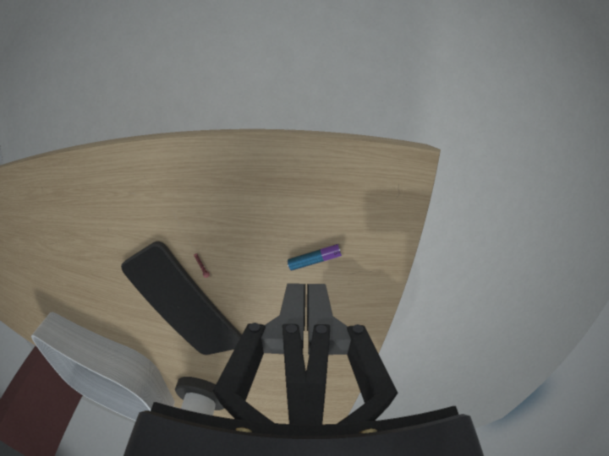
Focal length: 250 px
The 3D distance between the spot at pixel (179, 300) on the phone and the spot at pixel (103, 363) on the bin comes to 8.4 inches.
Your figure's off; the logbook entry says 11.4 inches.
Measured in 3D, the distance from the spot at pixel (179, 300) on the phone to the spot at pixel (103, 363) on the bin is 11.4 inches.
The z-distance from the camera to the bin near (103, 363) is 13.5 inches.
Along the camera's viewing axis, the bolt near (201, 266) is 11.4 inches out.
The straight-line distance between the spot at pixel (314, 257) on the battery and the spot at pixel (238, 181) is 4.5 inches.
